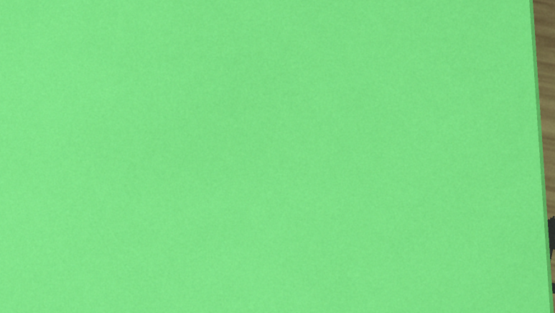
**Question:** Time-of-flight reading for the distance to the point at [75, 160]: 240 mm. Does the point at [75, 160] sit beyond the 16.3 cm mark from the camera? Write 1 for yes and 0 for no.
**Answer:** 1

